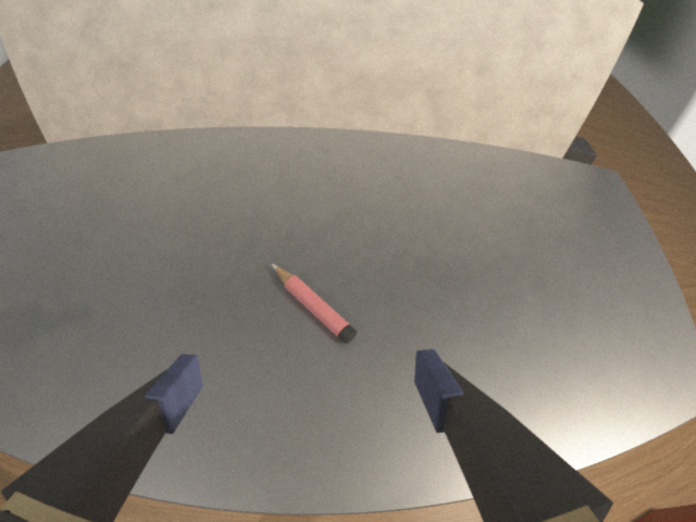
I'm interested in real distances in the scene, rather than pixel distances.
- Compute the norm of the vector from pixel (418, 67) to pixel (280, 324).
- 58.7 cm
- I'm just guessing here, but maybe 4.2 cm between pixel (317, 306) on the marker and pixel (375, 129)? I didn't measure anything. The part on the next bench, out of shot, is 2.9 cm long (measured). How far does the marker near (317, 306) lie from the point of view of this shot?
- 35.8 cm
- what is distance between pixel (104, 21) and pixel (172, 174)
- 41.8 cm
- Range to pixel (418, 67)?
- 64.9 cm
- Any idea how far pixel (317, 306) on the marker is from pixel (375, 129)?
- 55.9 cm
